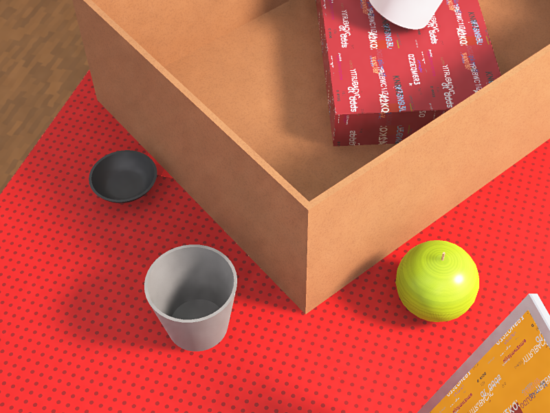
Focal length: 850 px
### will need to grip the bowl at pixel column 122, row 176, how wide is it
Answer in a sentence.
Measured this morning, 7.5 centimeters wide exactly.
The width of the bowl at pixel column 122, row 176 is 7.5 centimeters.

